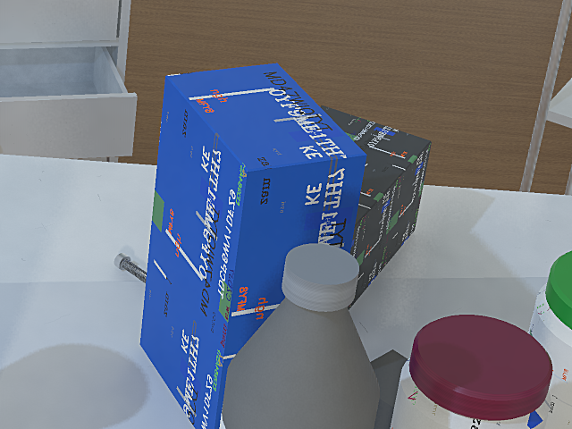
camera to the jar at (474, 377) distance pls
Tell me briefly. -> I'd say 29.3 inches.
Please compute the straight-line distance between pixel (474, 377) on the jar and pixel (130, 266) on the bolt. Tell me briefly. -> The distance is about 12.2 inches.
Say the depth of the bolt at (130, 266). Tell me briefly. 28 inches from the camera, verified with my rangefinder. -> 28 inches.
